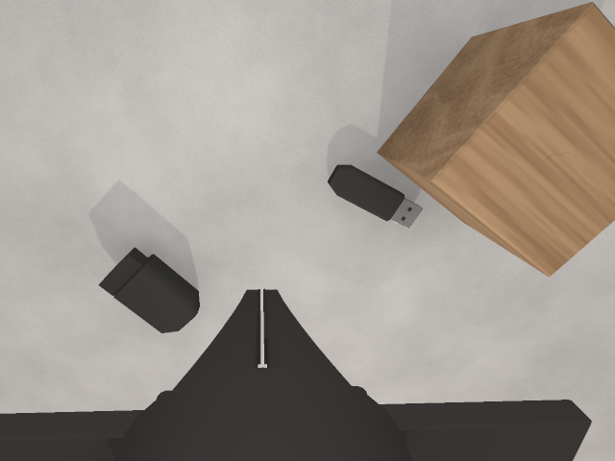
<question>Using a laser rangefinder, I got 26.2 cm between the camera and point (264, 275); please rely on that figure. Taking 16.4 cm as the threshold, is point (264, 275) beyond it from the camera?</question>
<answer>yes</answer>
